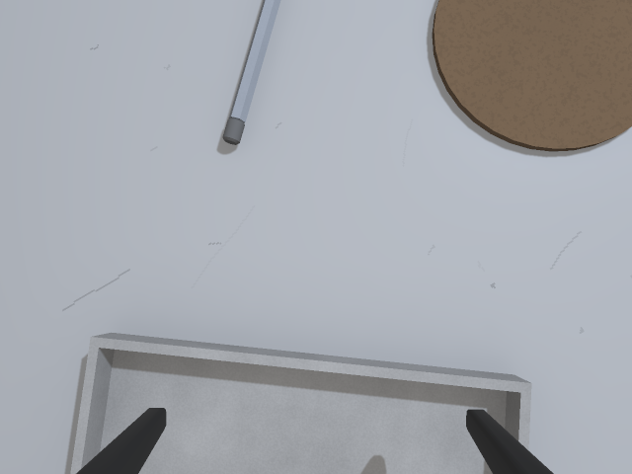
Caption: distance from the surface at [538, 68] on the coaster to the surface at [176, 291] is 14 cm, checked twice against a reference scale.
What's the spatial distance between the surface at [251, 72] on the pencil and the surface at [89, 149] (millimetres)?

62

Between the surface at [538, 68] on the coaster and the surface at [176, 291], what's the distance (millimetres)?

140

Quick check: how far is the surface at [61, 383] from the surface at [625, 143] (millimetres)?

200

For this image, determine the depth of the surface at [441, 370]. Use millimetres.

136

